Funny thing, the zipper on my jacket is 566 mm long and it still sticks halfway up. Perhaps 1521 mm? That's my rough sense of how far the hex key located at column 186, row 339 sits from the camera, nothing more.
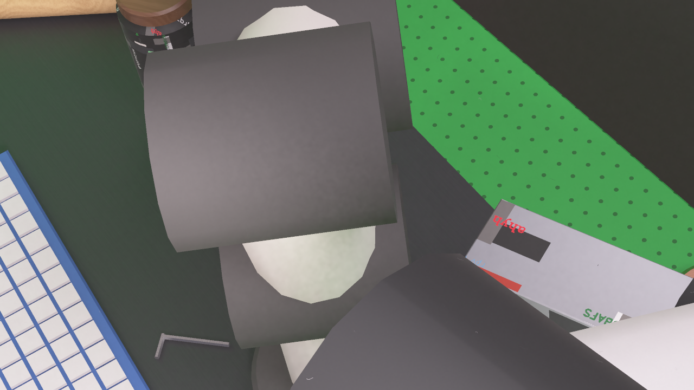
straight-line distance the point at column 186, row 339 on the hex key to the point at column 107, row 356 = 57 mm.
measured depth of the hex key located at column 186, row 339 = 1191 mm.
